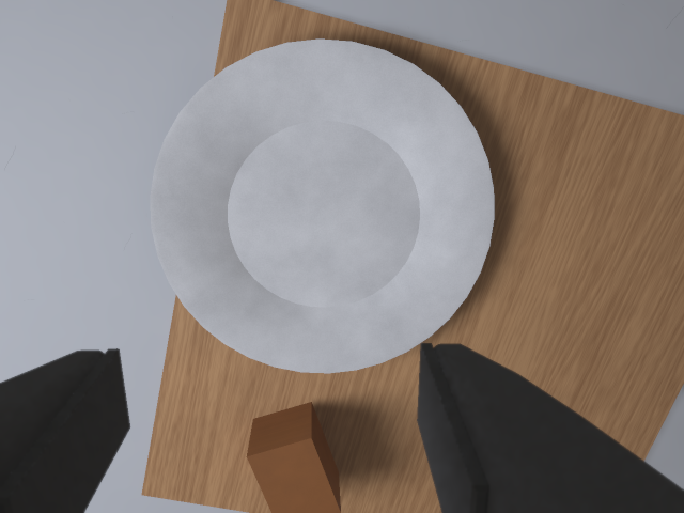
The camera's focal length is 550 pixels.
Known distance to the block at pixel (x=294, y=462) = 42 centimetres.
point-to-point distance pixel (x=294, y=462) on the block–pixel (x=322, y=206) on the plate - 19.4 centimetres
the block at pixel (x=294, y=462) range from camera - 42 centimetres
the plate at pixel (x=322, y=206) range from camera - 40.1 centimetres
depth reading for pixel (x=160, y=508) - 48.9 centimetres
